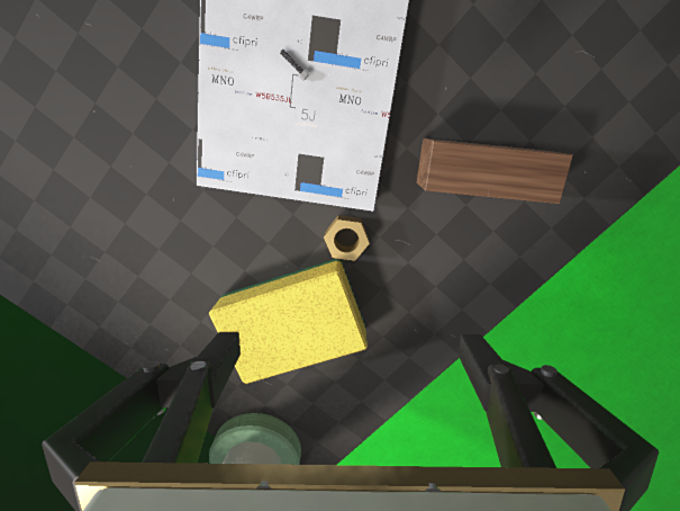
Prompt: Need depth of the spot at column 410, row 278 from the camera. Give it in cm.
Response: 34.4 centimeters

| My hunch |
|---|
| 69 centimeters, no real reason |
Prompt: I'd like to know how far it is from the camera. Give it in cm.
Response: 34.4 centimeters

